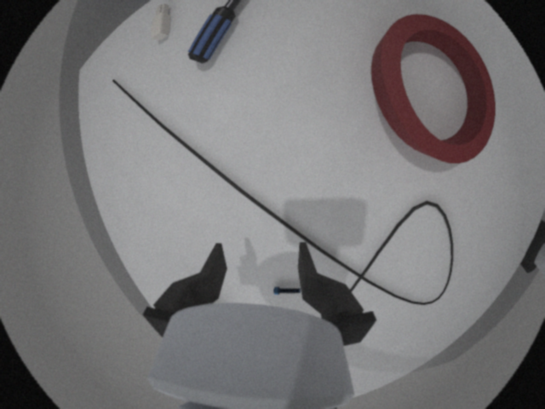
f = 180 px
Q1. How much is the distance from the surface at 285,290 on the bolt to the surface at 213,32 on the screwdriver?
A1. Roughly 23.7 centimeters.

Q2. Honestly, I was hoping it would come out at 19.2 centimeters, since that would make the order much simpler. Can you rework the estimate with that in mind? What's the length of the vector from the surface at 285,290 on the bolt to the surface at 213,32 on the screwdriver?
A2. Roughly 23.7 centimeters.

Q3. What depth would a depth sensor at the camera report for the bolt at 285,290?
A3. Roughly 17.8 centimeters.

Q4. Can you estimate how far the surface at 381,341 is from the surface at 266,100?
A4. Roughly 35.5 centimeters.

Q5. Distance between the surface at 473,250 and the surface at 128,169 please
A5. Roughly 41.6 centimeters.

